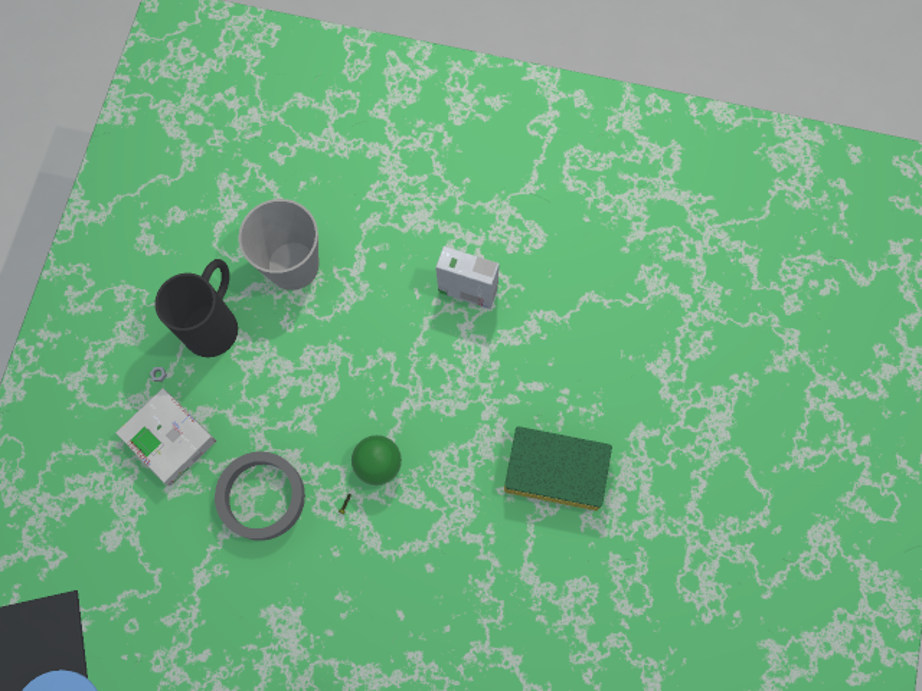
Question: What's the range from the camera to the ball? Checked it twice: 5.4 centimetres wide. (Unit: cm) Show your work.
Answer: Physical size = 5.4 cm (given)
Opposite edges: (352, 459), (401, 459)
Size in the image = 401 - 352 = 49 px
Focal length ≈ 1040 px
Depth = focal length * physical size / size in the image = 1040 * 5.4 / 49 = 114.6 cm
